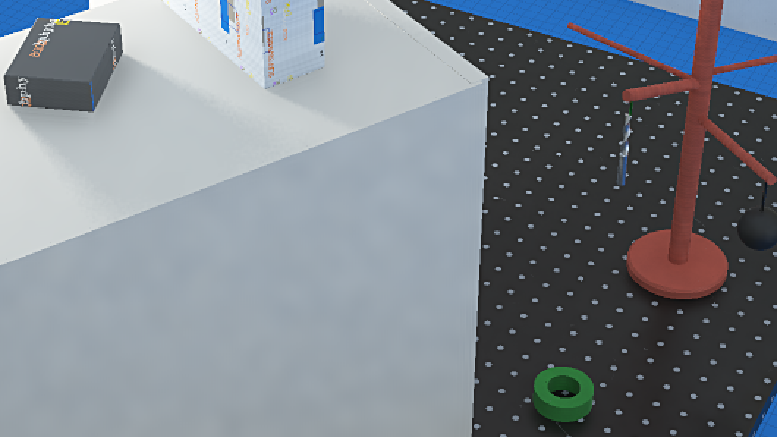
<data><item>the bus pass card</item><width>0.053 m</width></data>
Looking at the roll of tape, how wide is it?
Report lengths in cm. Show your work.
Depth ≈ 167.9 cm
Opposite edges: (534, 394), (593, 394)
Size in pixels = 593 − 534 = 59 px
Focal length ≈ 1730 px
Physical size = depth × size in pixels ÷ focal length = 167.9 × 59 ÷ 1730 = 5.7 cm
